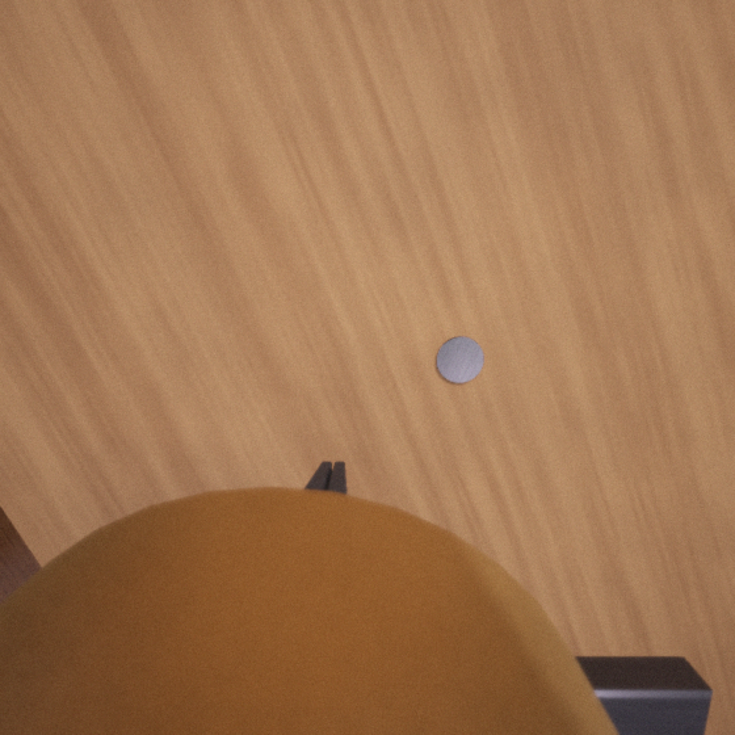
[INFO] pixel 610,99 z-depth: 154 millimeters
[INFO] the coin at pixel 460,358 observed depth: 174 millimeters
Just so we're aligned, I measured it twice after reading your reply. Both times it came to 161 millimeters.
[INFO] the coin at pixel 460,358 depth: 161 millimeters
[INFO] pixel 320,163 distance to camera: 148 millimeters
